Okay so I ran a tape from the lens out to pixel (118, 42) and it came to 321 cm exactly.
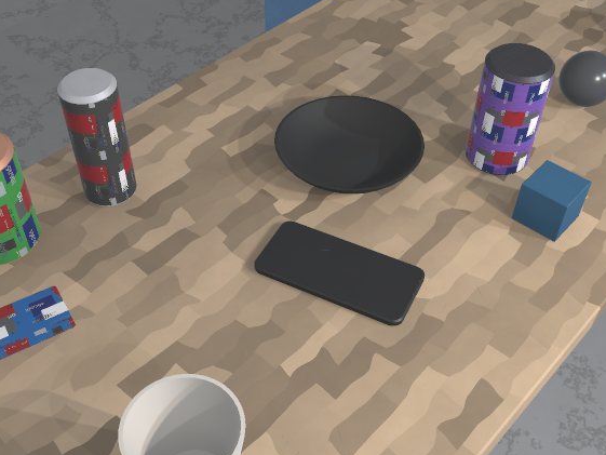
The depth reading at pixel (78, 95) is 80 cm.
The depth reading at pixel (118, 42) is 321 cm.
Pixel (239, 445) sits 59 cm from the camera.
